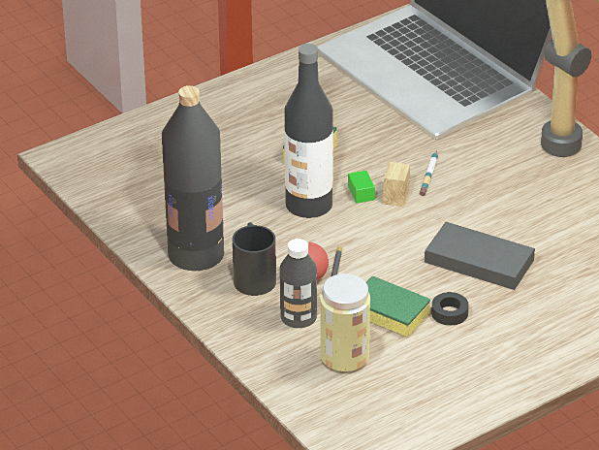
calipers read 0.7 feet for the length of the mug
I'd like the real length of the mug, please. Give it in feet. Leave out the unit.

0.7

